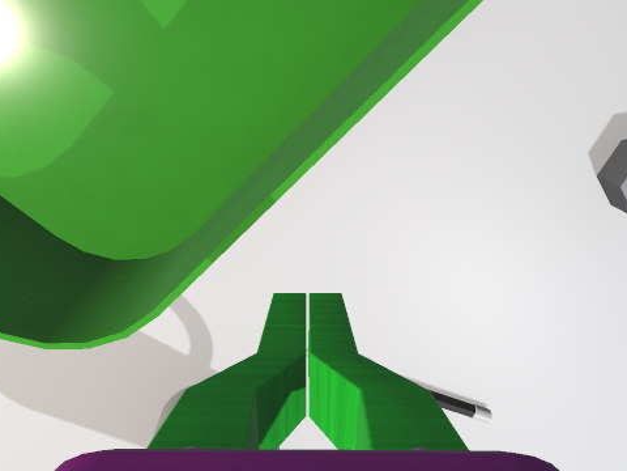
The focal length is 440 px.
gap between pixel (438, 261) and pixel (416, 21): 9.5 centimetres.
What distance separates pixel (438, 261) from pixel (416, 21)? 9.5 centimetres
